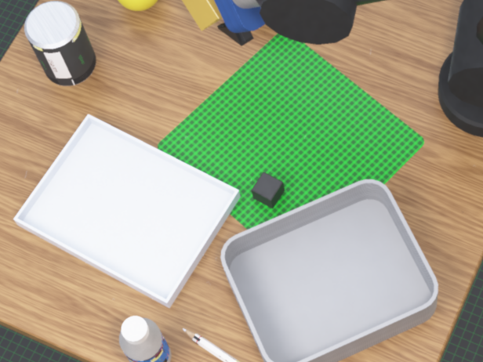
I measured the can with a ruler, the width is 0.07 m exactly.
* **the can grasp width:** 0.07 m
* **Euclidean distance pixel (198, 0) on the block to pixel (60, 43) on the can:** 0.19 m
